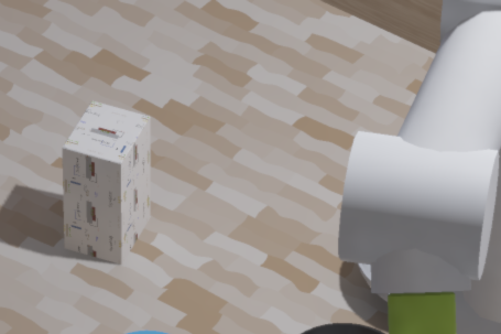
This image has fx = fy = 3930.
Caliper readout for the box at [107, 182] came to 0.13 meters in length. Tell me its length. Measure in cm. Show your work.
Actual size ≈ 13.0 cm (given)
Answer: 13.0 cm
